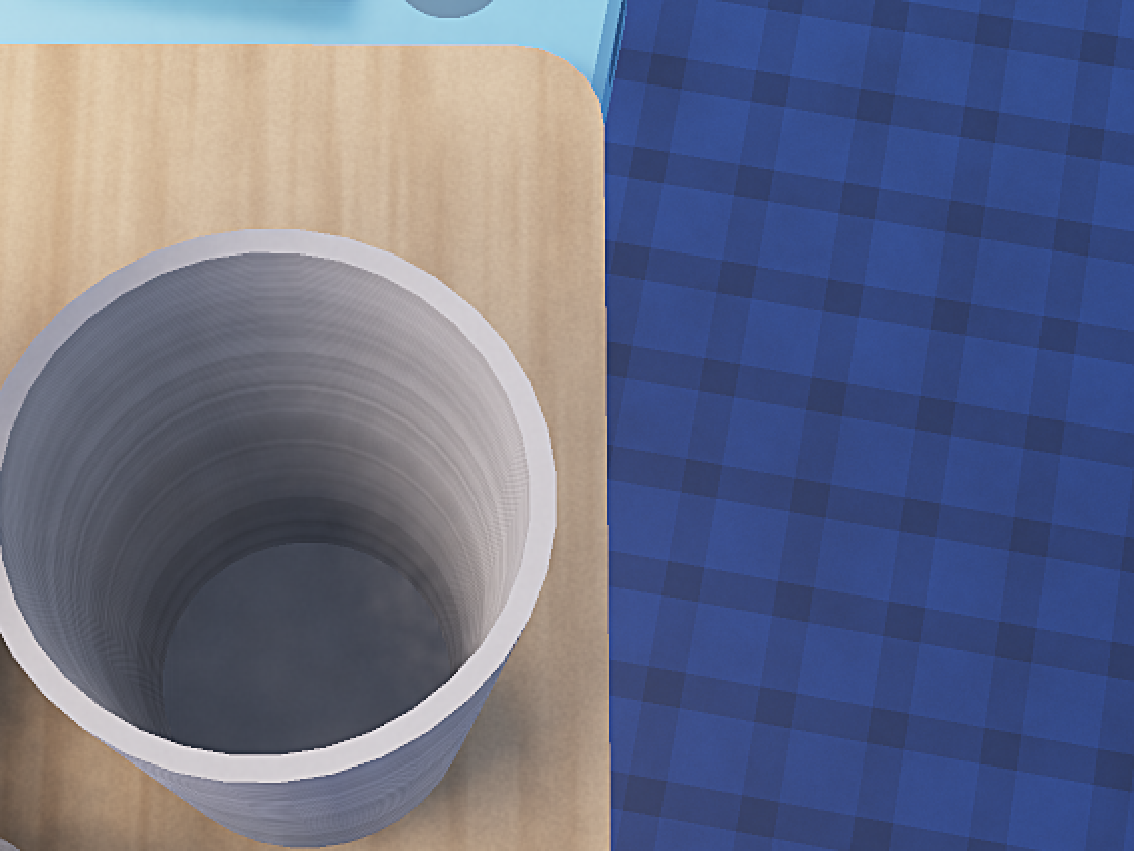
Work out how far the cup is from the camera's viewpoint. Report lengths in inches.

14.8 inches

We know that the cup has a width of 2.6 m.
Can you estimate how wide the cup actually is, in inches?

2.6 m can't be right. It looks like about 2.6 inches.

